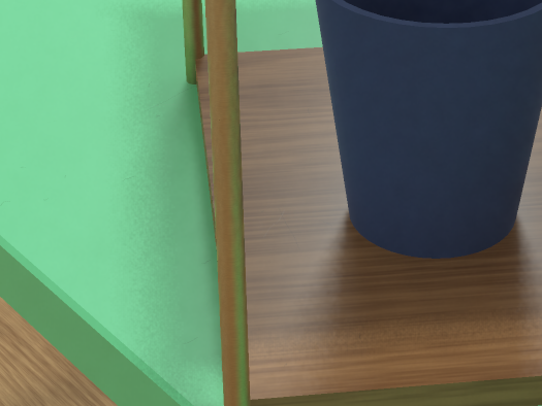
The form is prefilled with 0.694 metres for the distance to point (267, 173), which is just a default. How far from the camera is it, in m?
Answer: ~0.636 metres.
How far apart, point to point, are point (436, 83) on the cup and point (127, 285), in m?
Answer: ~0.135 metres.
